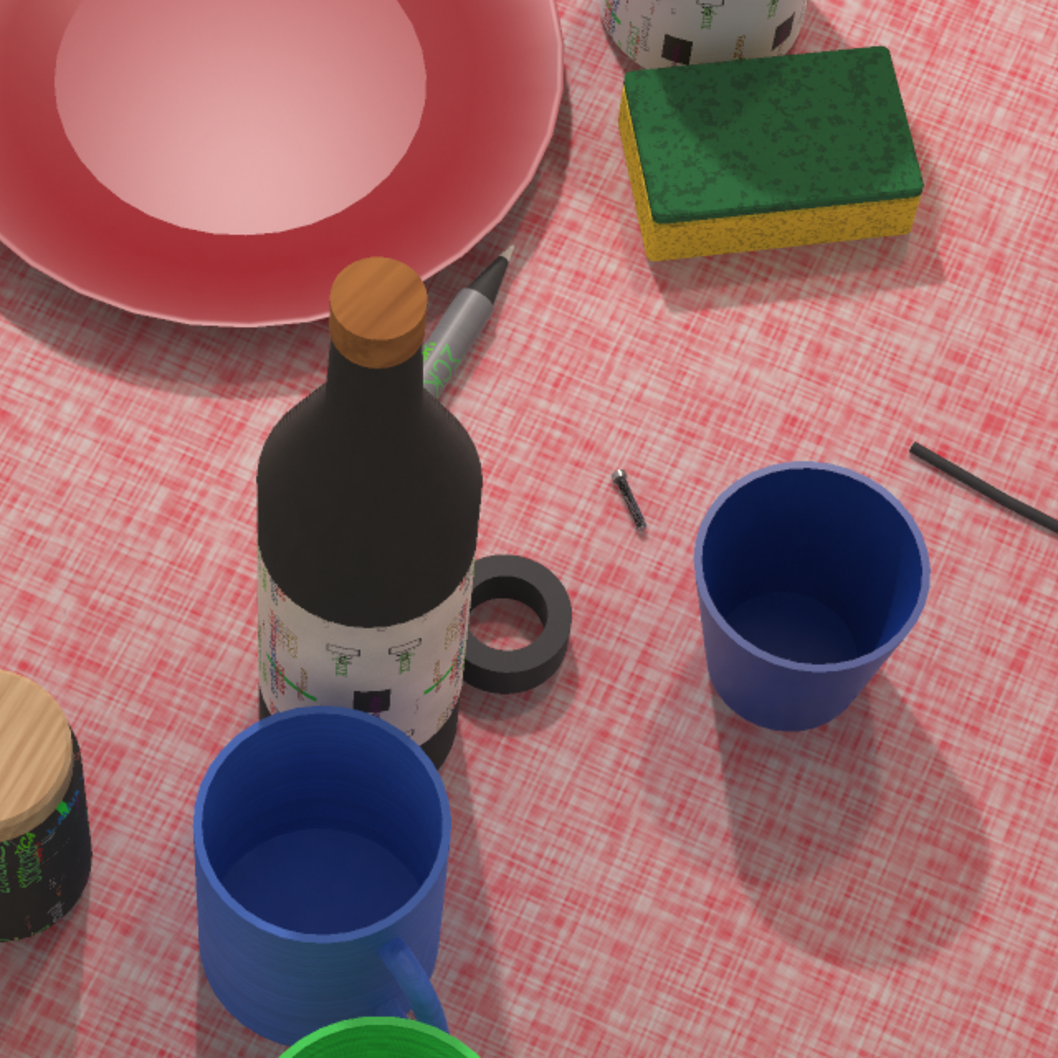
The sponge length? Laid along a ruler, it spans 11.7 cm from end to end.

It's 11.7 cm long.

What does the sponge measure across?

8 cm wide.

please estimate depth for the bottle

The camera is 117.3 cm from the bottle.

